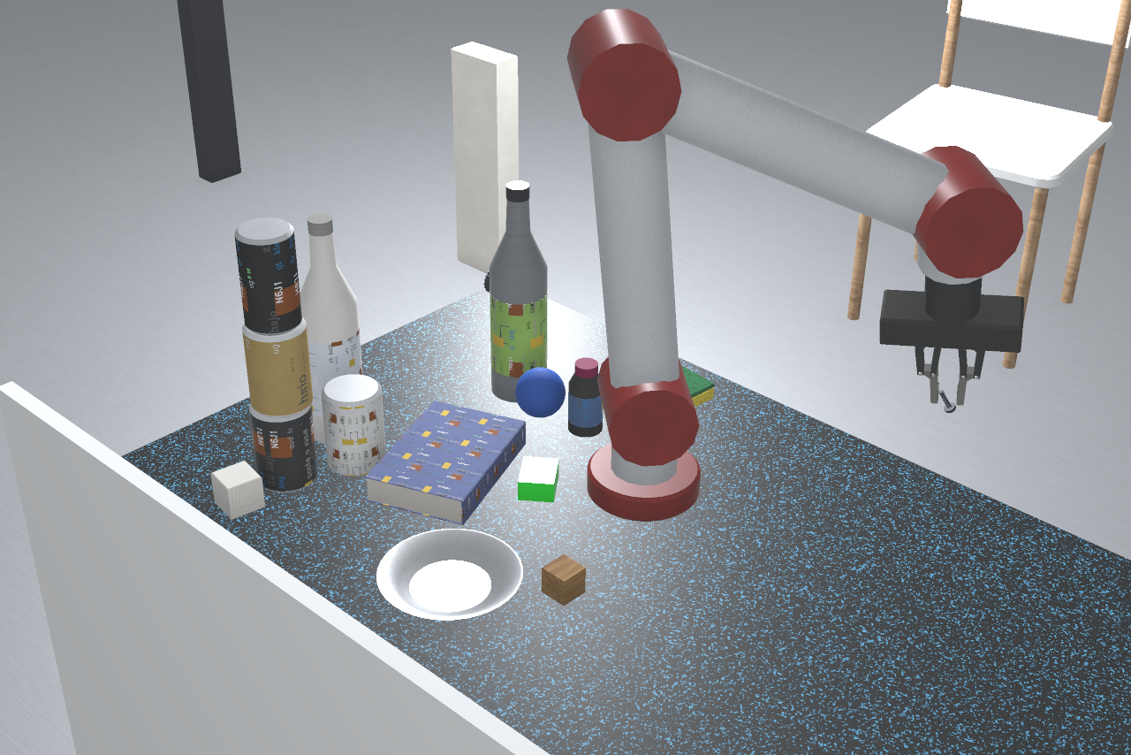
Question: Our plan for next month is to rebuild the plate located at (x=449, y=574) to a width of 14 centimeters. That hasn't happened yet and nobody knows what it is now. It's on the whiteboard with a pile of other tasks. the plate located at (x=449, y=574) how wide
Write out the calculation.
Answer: Depth ≈ 165.9 cm
Endpoints: (376, 574), (522, 574)
Size in pixels = 522 − 376 = 146 px
Focal length ≈ 1490 px
Actual size = depth × size in pixels / focal length = 165.9 × 146 / 1490 = 16.3 cm
